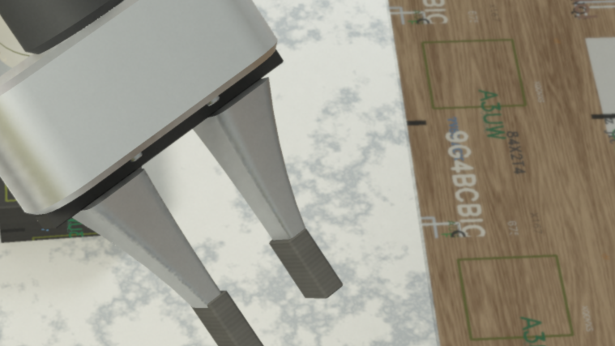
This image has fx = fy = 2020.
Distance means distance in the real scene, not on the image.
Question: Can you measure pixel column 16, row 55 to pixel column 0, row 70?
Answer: 25 millimetres

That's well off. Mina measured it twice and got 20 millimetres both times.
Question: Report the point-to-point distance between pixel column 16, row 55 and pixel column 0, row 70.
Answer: 20 millimetres

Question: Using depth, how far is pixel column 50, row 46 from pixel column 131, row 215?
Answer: 50 millimetres

